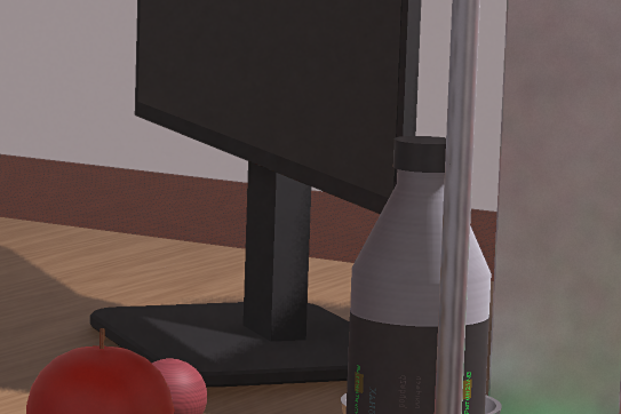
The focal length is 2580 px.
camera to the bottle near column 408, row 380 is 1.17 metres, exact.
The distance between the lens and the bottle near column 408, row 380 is 1.17 metres.
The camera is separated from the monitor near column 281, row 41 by 1.65 metres.
